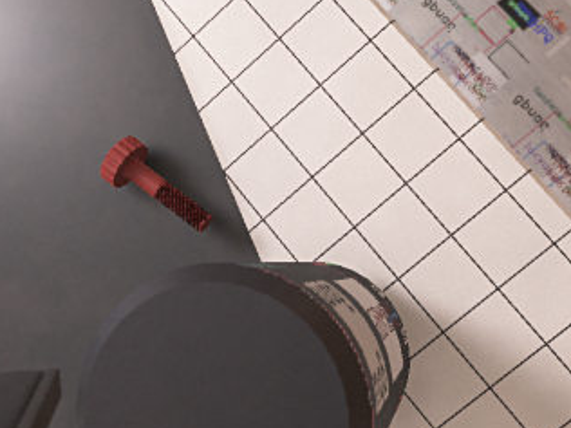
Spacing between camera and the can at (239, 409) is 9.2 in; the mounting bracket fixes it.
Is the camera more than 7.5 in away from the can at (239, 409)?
Yes
